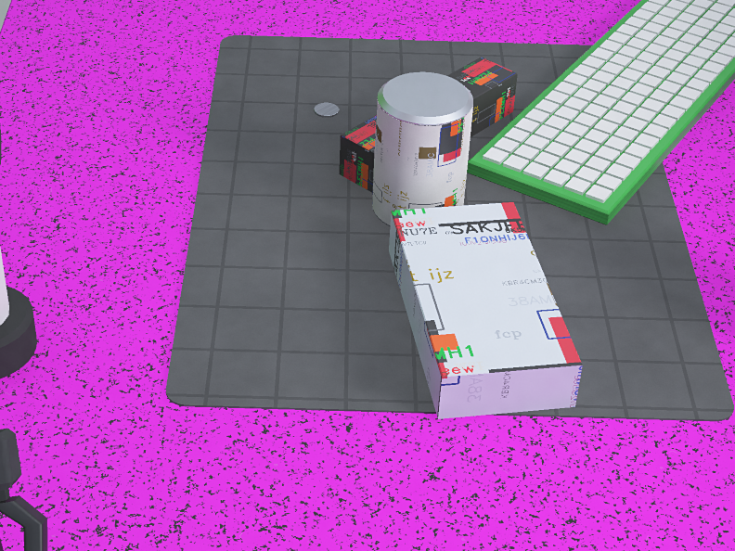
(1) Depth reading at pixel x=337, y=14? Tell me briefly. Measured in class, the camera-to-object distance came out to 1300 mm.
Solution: You said it's 1300 mm.
